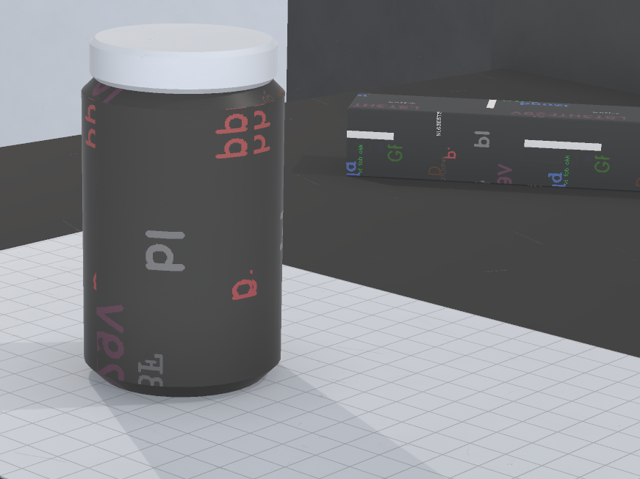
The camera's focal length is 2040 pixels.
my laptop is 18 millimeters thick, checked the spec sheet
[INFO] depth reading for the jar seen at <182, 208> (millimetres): 730
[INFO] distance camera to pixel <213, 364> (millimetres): 747
